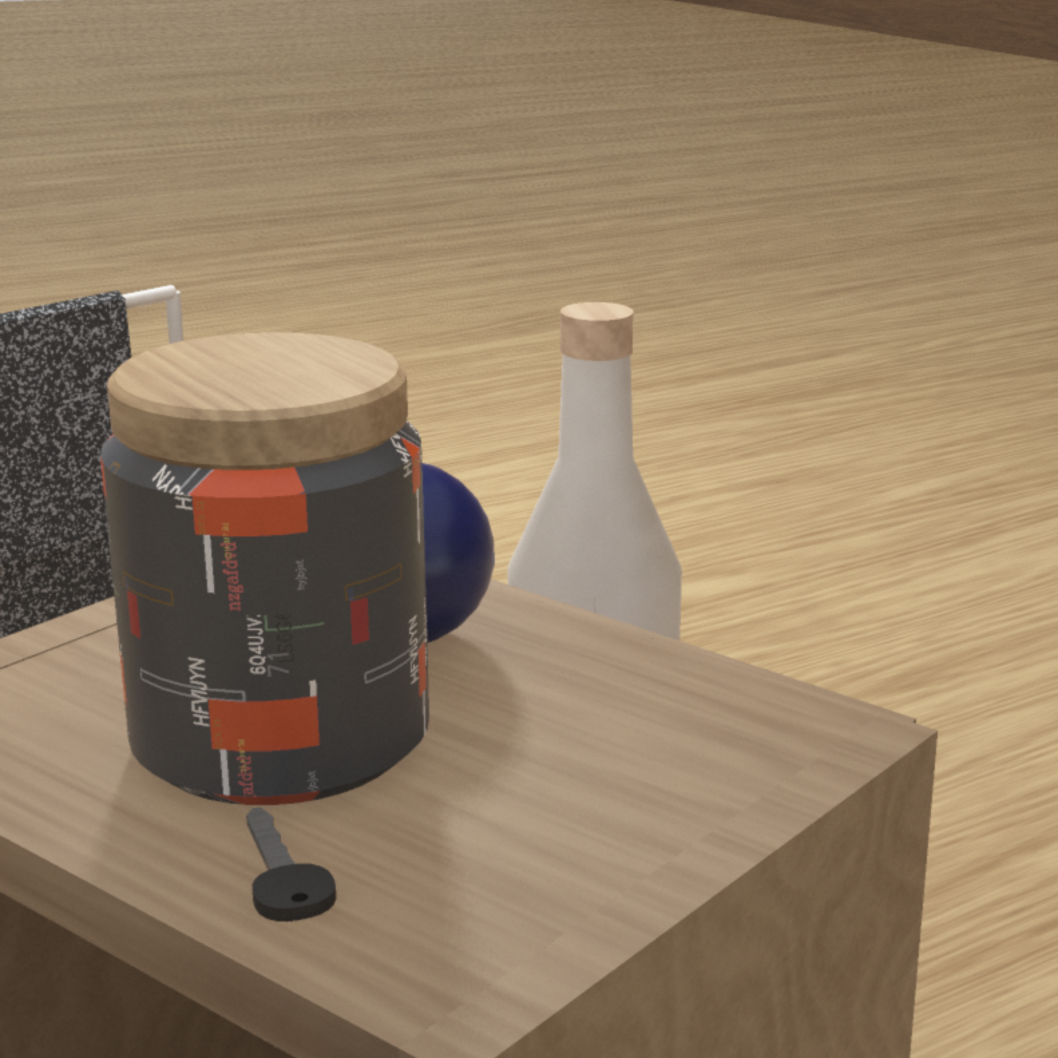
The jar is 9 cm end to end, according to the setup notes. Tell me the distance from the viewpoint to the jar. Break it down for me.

Actual size = 9.0 cm (given)
Endpoints: (253, 334), (282, 802)
Size in the image = √((282 − 253)² + (802 − 334)²) = 469 px
Focal length ≈ 1840 px
Distance = focal length × actual size ÷ size in the image = 1840 × 9.0 ÷ 469 = 35.3 cm
